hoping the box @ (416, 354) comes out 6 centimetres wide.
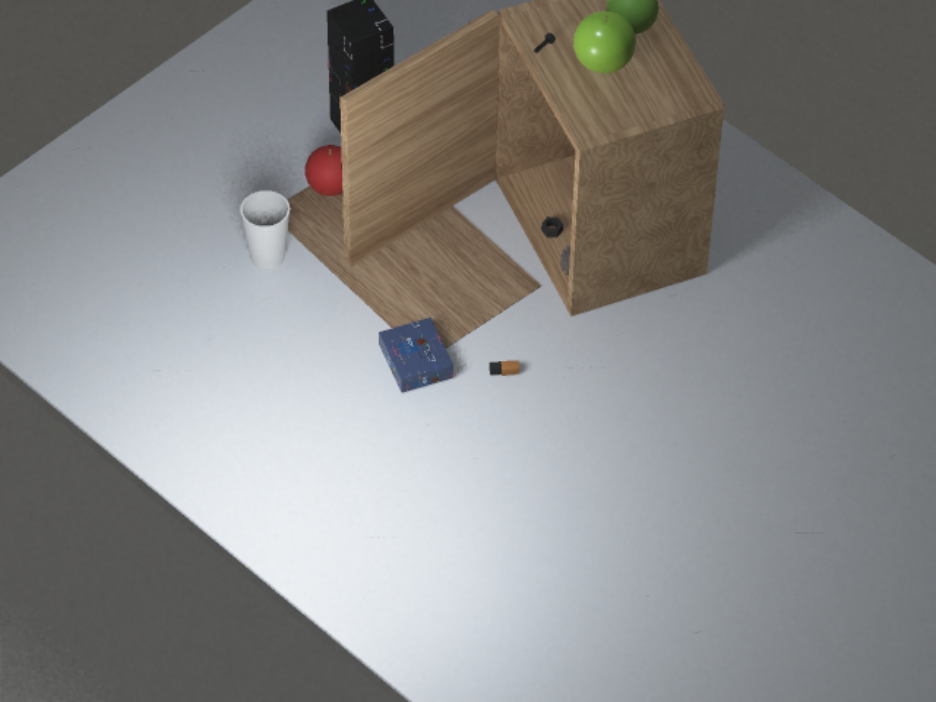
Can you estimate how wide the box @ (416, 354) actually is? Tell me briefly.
About 8 centimetres.
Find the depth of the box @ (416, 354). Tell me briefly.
It's 444 centimetres away.
